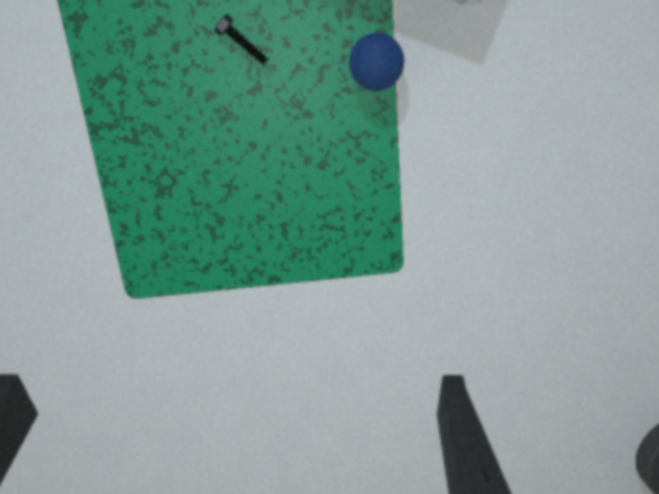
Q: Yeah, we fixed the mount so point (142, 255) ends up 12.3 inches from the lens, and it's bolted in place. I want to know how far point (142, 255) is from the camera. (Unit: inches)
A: 12.3 inches
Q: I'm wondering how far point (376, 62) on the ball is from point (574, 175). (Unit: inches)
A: about 5.2 inches
